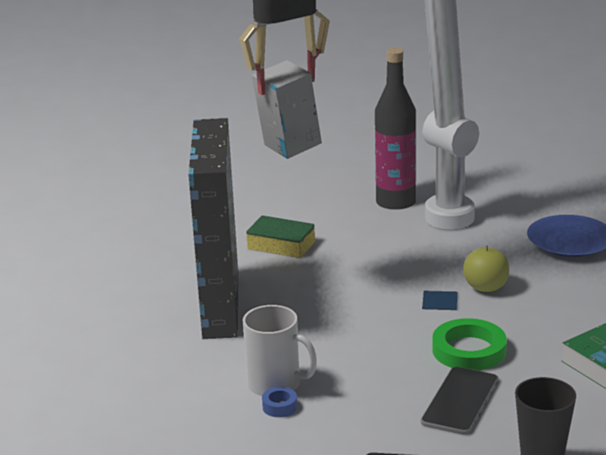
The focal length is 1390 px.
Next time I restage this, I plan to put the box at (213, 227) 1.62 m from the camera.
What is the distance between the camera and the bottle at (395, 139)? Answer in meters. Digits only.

2.54

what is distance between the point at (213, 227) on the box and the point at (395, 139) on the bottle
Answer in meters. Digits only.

0.53

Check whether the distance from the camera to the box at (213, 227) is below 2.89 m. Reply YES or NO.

YES

